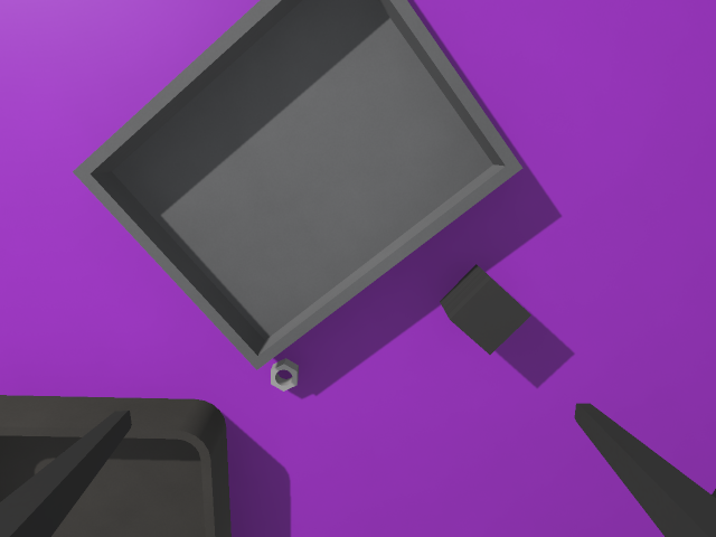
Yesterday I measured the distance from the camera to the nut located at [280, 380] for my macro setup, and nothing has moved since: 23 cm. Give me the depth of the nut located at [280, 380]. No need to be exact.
23 cm

